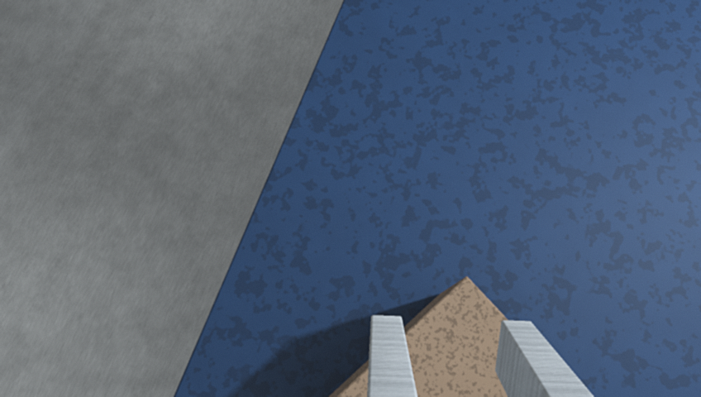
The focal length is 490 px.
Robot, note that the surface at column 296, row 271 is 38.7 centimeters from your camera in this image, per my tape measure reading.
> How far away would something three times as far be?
116.1 centimeters
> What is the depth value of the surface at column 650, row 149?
41.7 centimeters
